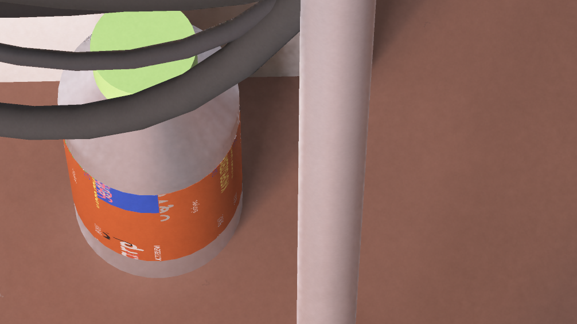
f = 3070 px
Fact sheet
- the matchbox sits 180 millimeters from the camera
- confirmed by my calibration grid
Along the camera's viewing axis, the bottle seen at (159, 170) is 884 millimeters out.
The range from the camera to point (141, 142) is 877 millimeters.
